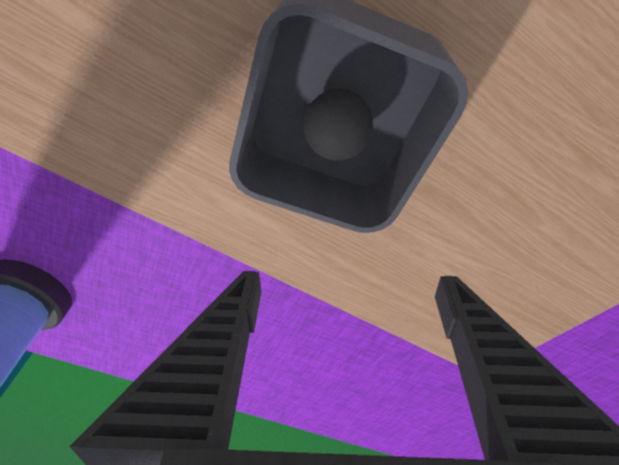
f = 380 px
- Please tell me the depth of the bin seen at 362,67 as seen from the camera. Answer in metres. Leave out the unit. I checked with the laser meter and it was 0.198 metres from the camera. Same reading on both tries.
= 0.198
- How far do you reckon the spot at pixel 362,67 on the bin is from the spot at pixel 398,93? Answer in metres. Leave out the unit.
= 0.024
